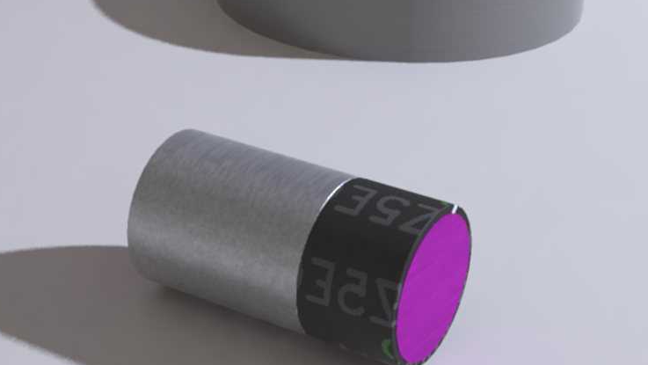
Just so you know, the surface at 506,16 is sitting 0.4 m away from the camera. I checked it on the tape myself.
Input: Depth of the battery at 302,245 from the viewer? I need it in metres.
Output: 0.262 m
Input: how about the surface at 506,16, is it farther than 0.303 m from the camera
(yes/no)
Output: Yes
